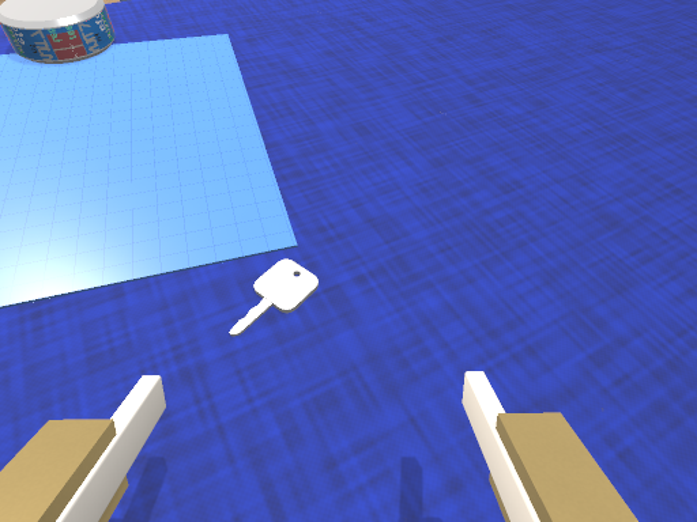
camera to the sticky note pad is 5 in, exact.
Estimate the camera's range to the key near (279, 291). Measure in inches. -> 9 in
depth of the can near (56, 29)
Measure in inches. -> 14 in
